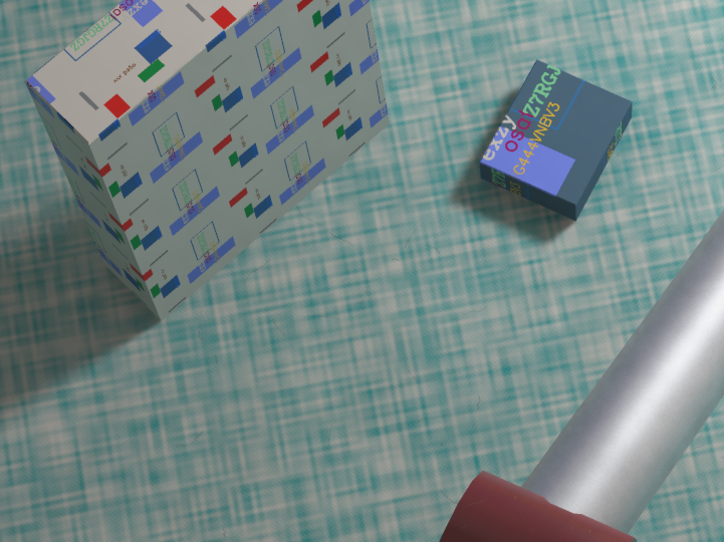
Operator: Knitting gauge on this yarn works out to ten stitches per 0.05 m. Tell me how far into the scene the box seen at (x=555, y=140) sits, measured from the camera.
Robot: 1.8 m
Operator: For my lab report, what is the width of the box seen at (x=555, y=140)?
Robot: 0.07 m
